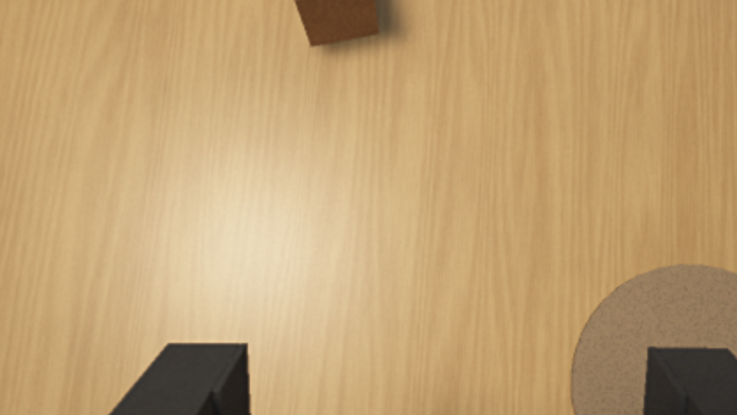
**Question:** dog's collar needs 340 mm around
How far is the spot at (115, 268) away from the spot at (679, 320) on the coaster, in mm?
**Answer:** 213 mm

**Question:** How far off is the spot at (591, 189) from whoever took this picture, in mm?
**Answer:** 301 mm

